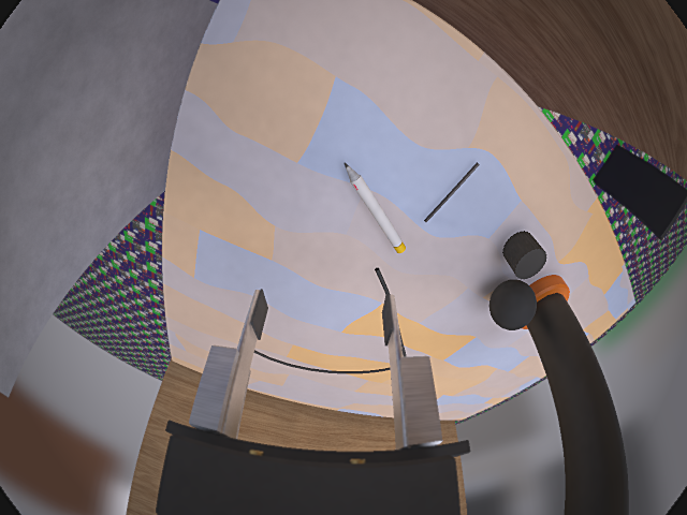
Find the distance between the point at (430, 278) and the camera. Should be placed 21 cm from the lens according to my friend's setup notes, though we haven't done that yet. 25.2 cm
